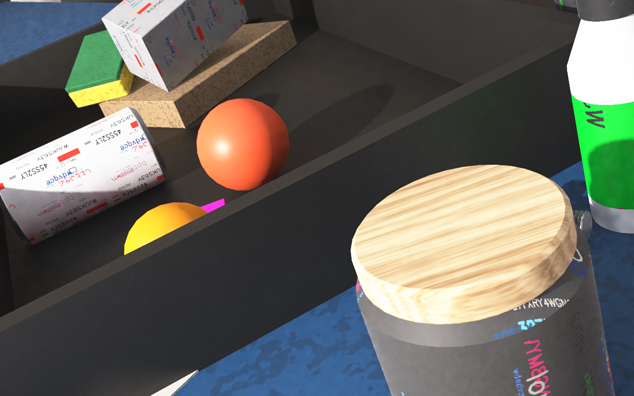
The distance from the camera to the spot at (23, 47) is 52 inches.
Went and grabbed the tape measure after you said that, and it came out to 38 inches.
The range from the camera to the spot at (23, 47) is 38 inches.
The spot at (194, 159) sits 19 inches from the camera.
